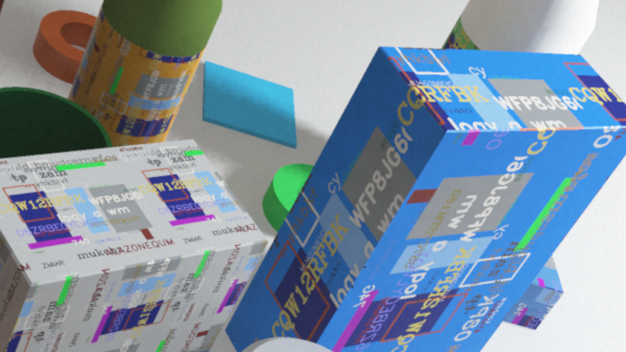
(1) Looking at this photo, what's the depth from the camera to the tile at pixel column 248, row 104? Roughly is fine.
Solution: About 83 centimeters
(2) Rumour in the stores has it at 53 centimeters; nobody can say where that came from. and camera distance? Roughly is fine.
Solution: About 83 centimeters
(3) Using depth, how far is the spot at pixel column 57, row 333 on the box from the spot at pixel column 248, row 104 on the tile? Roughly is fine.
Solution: About 43 centimeters
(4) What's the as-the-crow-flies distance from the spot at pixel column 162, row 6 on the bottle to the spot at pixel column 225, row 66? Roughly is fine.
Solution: About 24 centimeters
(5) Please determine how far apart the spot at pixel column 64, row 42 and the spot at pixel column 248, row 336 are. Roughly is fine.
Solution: About 25 centimeters
